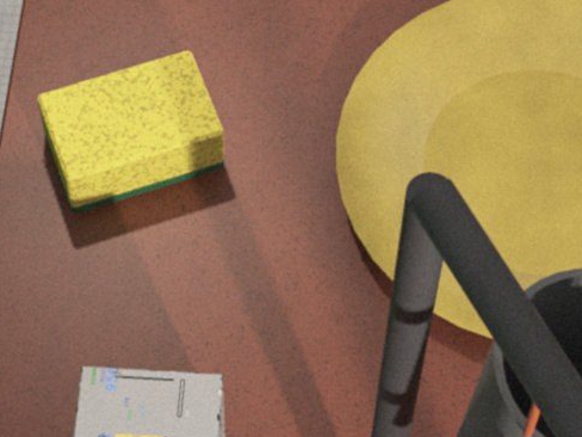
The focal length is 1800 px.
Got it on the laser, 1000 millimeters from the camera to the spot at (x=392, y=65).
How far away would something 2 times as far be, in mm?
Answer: 2000 millimeters
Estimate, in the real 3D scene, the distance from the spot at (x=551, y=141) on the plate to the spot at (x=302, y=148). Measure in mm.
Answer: 137 millimeters
